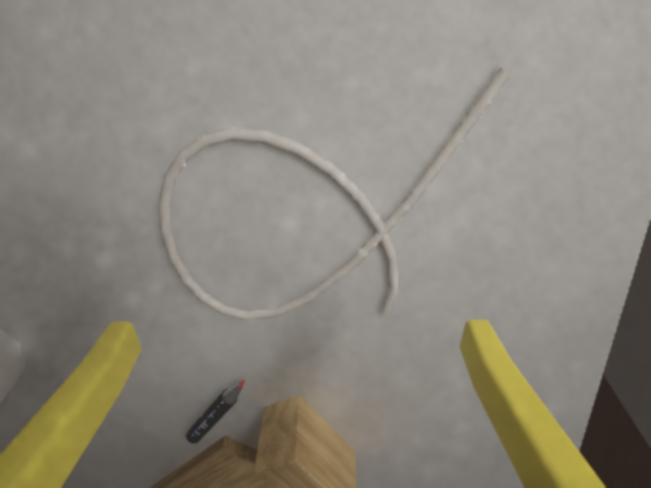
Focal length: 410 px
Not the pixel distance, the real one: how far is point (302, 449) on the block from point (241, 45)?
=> Around 10.3 inches.
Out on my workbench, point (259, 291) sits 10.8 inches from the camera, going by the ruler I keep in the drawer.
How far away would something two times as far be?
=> 21.6 inches.
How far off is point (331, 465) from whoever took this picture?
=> Around 13.3 inches.
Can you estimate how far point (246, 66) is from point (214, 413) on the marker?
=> Around 10.4 inches.
